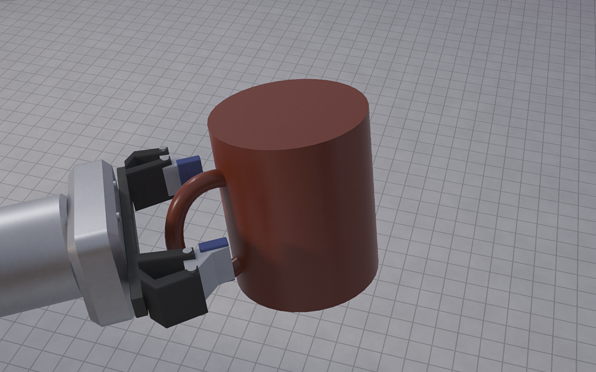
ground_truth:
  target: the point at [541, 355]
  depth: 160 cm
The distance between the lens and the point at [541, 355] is 160 cm.
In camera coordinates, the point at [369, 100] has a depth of 232.5 cm.
